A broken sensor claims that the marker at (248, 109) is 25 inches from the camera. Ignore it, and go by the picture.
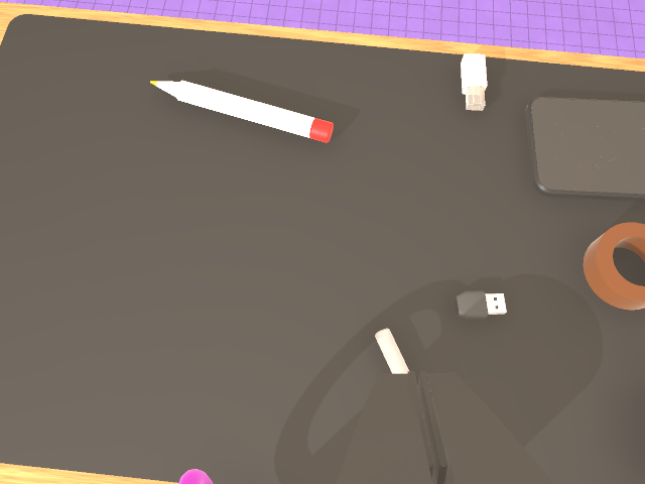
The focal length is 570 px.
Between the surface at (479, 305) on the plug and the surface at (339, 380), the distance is 4 inches.
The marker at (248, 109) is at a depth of 15 inches.
